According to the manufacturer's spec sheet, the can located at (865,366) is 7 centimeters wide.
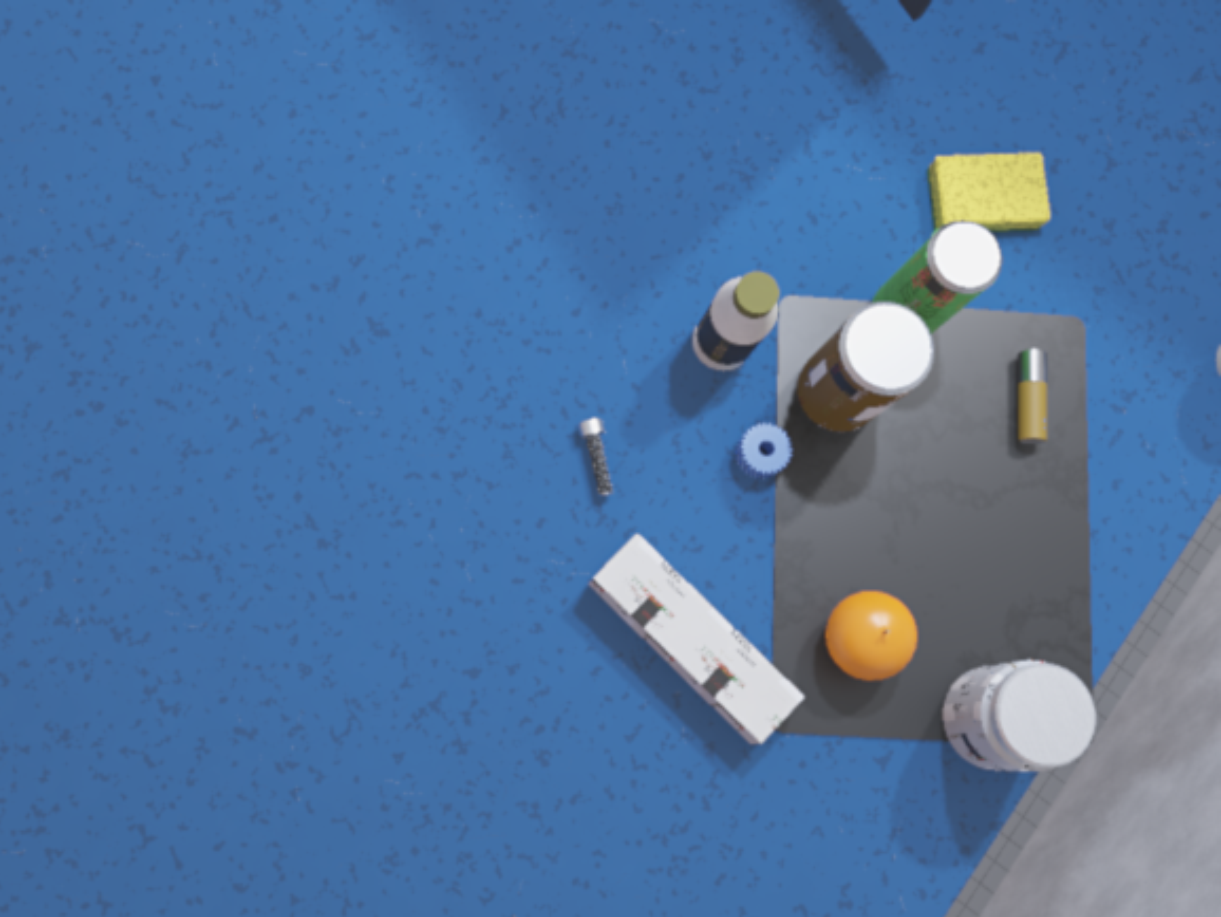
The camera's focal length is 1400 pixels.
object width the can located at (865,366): 7 centimeters.
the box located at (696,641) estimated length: 19 centimeters.
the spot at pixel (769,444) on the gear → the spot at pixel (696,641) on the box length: 18 centimeters.
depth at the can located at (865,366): 108 centimeters.
